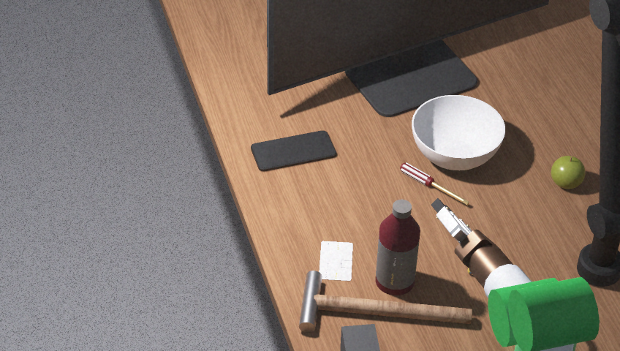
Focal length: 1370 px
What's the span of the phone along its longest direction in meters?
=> It measures roughly 0.15 m.
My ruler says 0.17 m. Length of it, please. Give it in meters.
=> 0.17 m.
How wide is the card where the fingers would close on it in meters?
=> 0.06 m wide.
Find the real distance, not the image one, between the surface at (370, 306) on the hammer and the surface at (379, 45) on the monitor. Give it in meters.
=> Straight line: 0.65 m.
